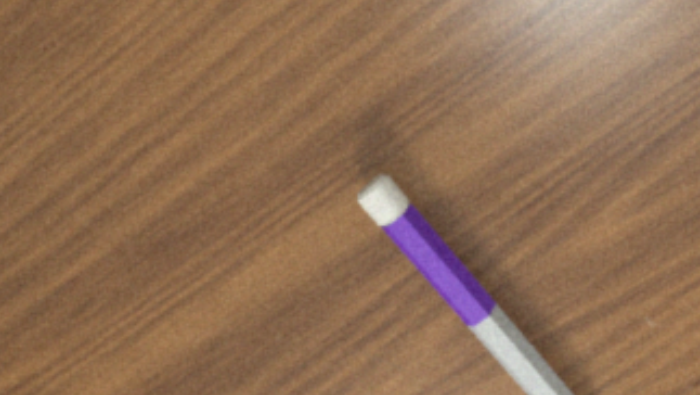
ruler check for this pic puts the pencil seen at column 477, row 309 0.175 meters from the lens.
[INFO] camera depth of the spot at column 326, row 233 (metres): 0.184
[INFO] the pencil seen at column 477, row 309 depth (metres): 0.175
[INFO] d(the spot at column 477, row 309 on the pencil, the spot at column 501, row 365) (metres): 0.023
